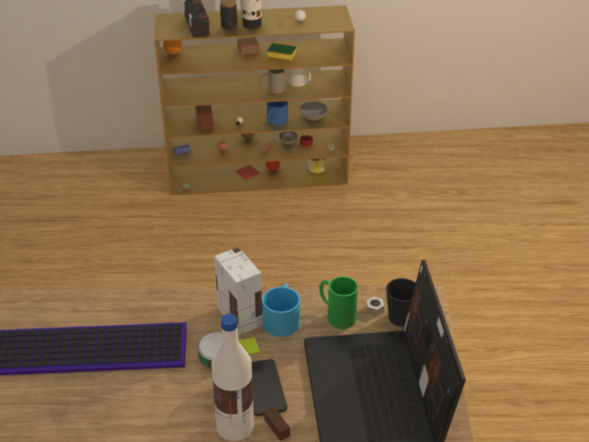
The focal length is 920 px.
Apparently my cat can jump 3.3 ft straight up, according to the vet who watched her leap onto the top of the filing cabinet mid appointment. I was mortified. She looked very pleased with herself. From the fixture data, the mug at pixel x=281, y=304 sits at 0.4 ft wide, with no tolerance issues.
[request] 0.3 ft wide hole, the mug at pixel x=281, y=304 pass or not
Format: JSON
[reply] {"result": false}
